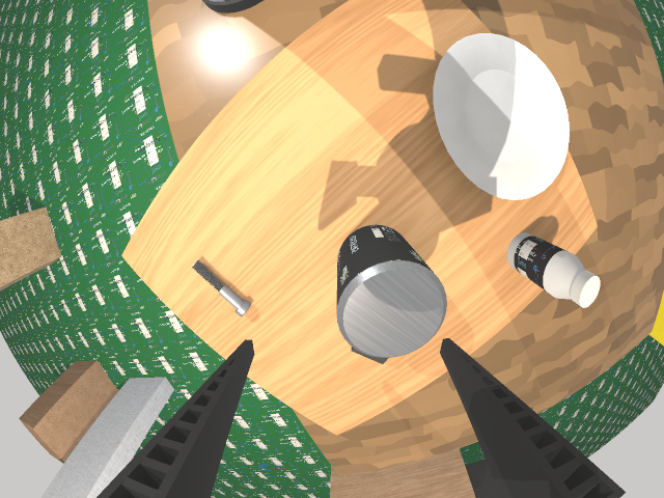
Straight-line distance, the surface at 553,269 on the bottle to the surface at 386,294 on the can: 0.168m.
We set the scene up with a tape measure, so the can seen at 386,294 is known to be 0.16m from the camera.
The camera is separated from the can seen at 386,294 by 0.16m.
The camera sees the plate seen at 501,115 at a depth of 0.217m.
